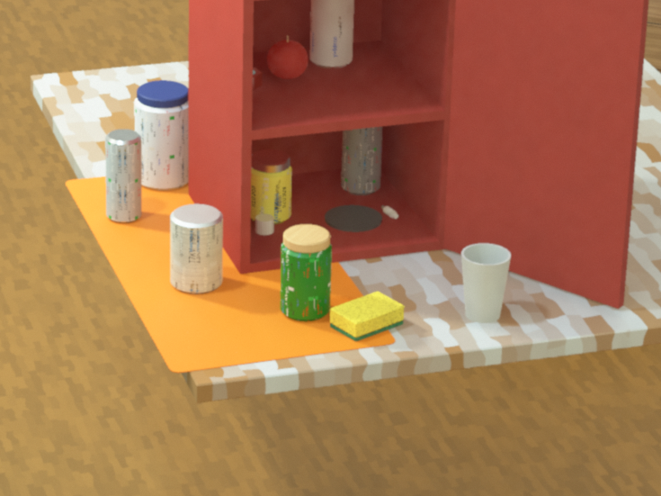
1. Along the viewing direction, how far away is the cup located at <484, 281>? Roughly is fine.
I'd estimate 364cm.
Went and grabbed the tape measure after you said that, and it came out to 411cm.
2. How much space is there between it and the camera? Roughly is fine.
411cm from the camera.
